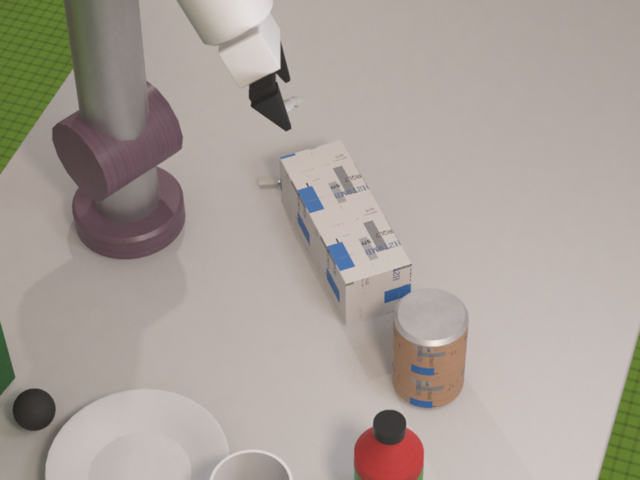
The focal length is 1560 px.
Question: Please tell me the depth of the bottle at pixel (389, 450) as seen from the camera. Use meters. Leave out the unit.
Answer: 1.4

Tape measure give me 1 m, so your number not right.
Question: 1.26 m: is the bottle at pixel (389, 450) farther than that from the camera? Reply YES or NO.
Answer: NO

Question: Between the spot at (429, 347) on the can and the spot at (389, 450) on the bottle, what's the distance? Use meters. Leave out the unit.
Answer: 0.1

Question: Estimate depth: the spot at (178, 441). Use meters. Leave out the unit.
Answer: 1.12

